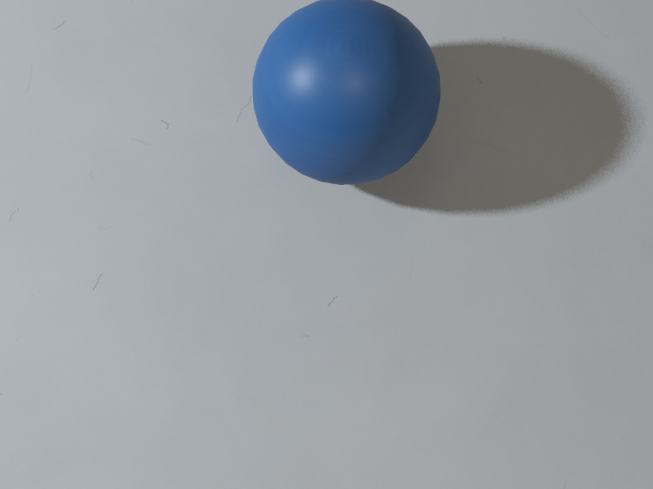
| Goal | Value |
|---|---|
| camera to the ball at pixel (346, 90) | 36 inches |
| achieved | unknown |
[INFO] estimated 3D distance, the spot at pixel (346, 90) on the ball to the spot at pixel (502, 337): 4 inches.
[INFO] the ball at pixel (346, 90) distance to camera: 26 inches.
